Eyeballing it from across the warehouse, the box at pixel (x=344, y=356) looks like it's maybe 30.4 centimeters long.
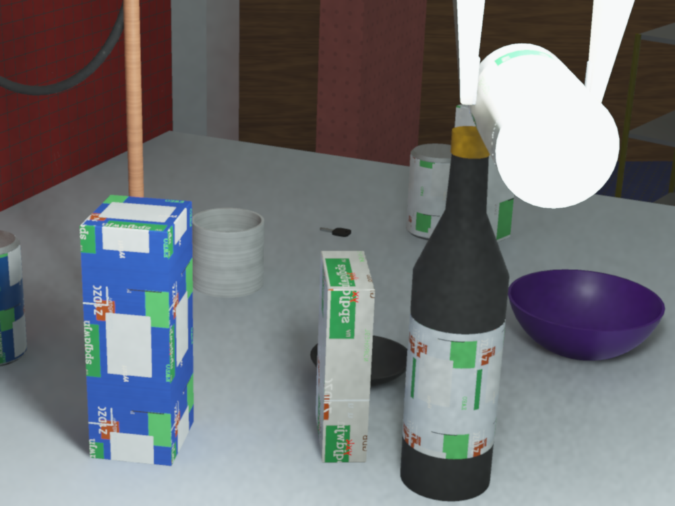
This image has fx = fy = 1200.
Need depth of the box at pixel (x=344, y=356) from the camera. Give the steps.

Physical size ≈ 18.0 cm
Edge pixels: (341, 462), (348, 251)
Size in the image = √((348 - 341)² + (462 - 251)²) = 211 px
Distance = focal length · physical size / size in the image = 1200 · 18.0 / 211 = 102.4 cm
